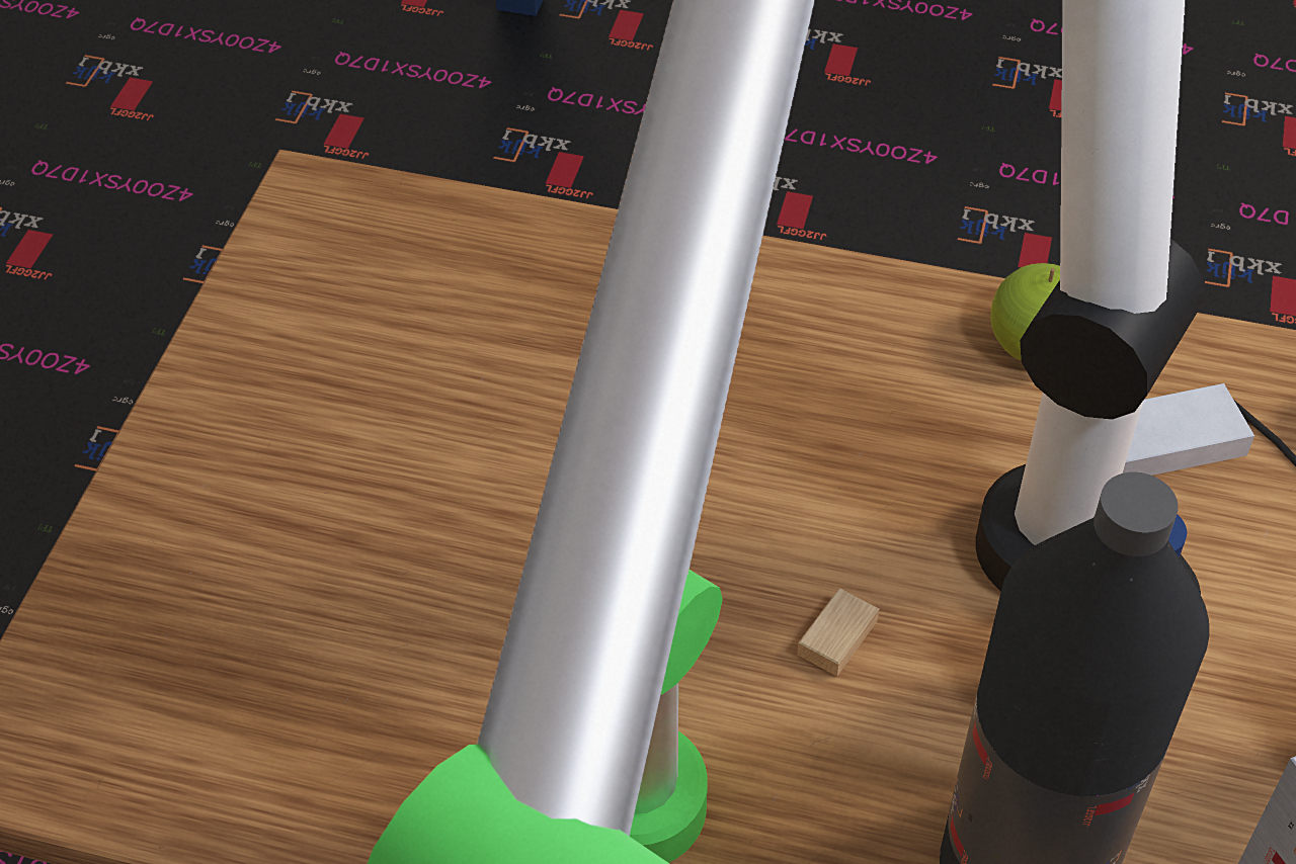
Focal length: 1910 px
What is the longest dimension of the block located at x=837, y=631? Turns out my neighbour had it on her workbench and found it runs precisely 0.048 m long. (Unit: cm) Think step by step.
Real size = 4.8 cm, as given
Answer: 4.8 cm
